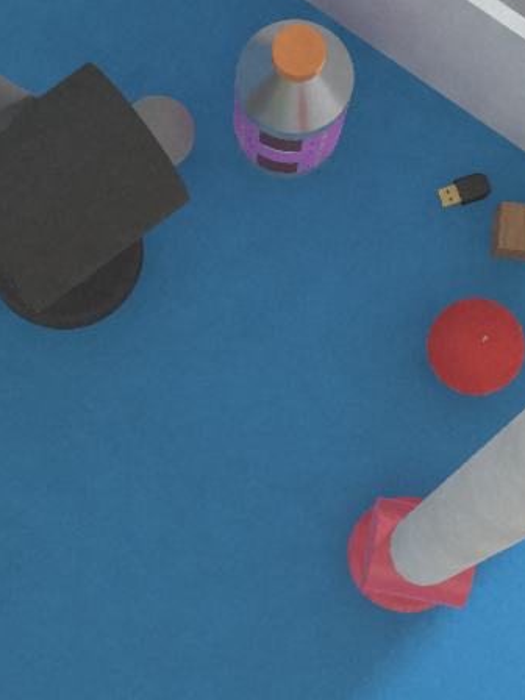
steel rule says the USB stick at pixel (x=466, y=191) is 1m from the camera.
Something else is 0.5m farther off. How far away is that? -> 1.5m
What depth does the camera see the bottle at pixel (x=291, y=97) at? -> 0.886m
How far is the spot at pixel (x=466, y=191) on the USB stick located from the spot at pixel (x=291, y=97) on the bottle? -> 0.158m
